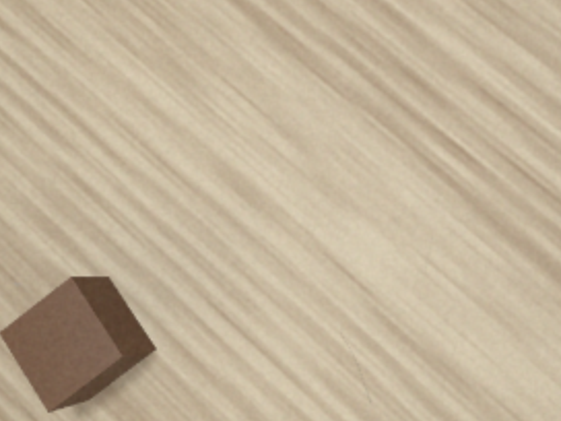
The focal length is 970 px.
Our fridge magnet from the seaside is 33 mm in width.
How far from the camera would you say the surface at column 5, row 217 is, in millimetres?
371 mm

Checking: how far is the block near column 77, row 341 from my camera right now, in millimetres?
326 mm

